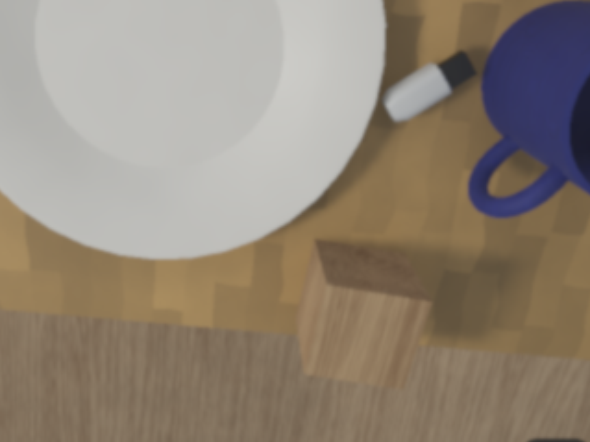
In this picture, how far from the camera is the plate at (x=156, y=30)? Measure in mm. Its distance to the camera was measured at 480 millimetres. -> 480
